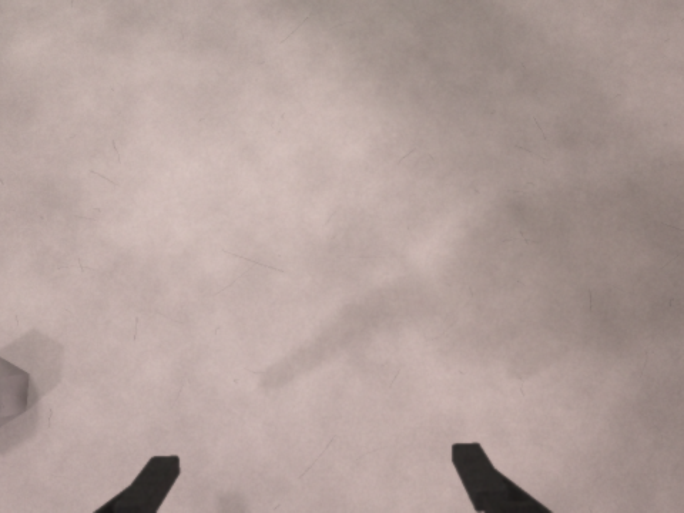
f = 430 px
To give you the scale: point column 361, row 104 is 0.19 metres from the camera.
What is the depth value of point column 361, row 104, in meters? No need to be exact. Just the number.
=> 0.19
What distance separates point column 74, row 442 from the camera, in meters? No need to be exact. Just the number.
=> 0.16
